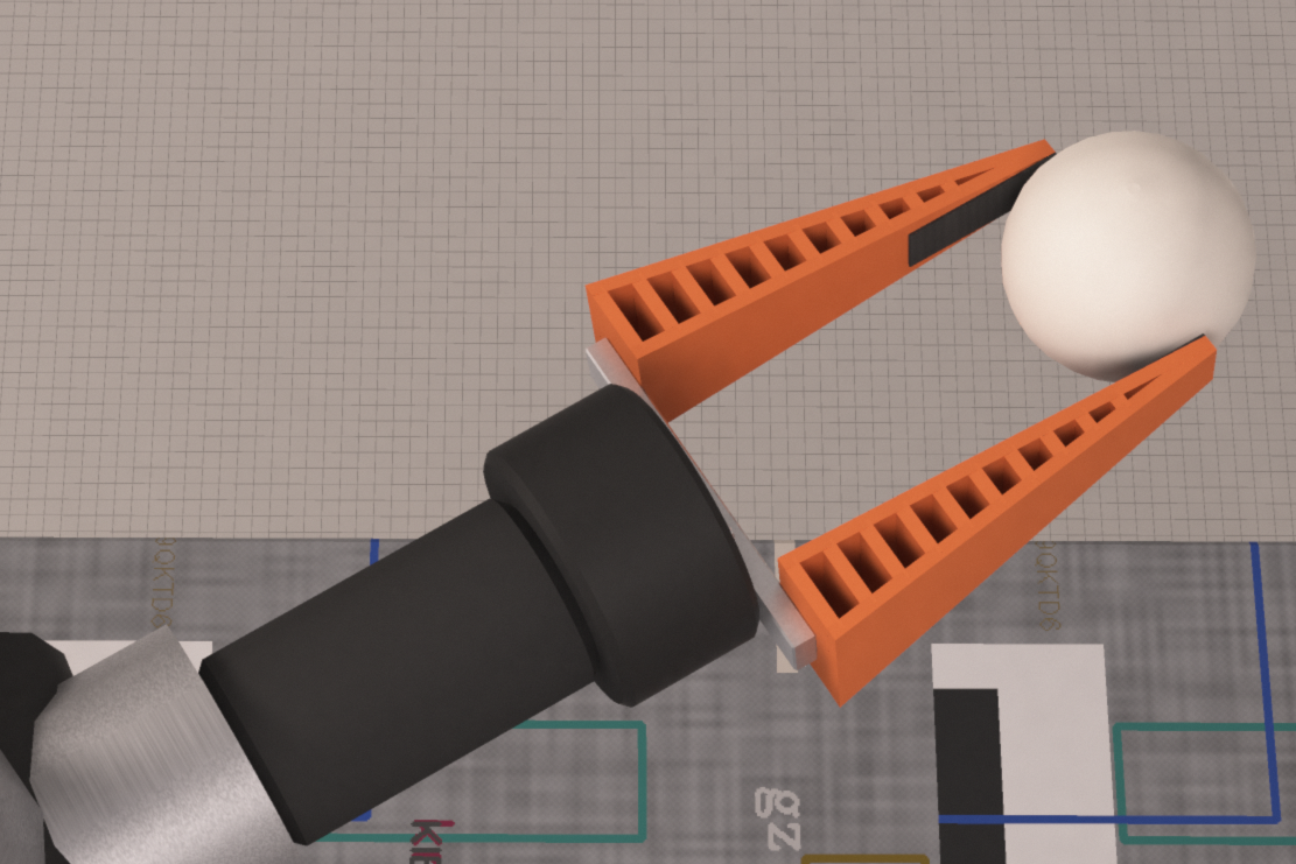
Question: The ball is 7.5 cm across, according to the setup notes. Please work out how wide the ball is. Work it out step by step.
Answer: Real size ≈ 7.5 cm (as stated)
No estimate is needed, so the answer is 7.5 cm.
